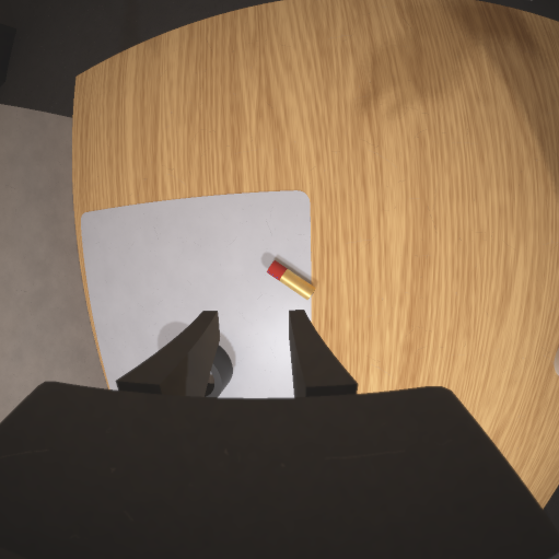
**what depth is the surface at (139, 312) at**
about 20.4 in

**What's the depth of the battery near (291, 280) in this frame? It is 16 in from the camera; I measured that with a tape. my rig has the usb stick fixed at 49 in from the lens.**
16 in

